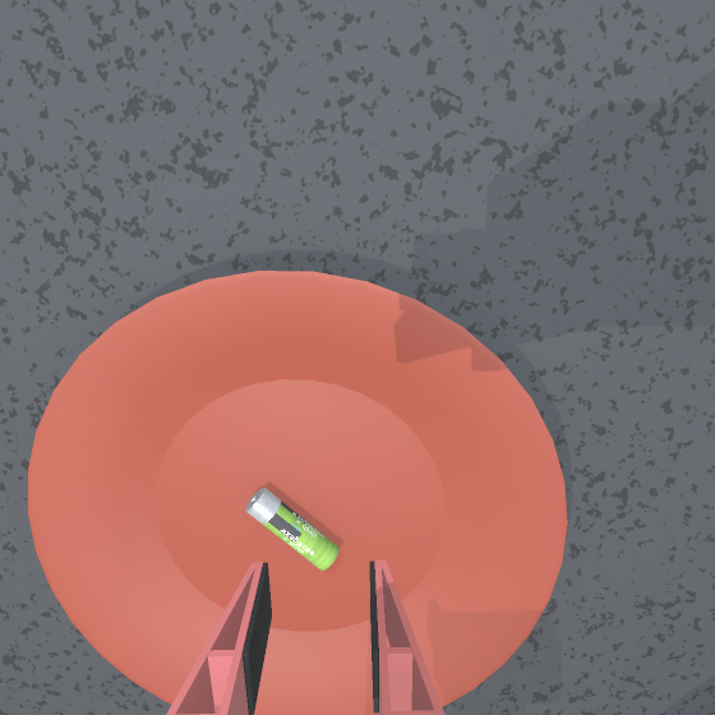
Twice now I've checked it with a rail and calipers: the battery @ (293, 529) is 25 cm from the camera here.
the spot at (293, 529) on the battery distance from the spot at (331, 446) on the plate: 4 cm.
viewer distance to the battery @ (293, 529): 25 cm.
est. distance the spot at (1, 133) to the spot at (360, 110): 13.9 cm.
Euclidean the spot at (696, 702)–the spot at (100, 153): 38.6 cm.
